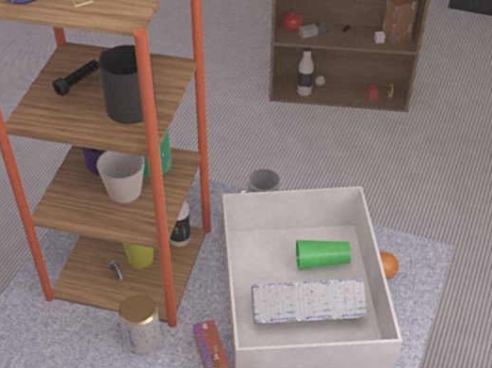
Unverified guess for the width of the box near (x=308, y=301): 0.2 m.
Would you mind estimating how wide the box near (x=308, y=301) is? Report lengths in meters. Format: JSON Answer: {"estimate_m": 0.08}
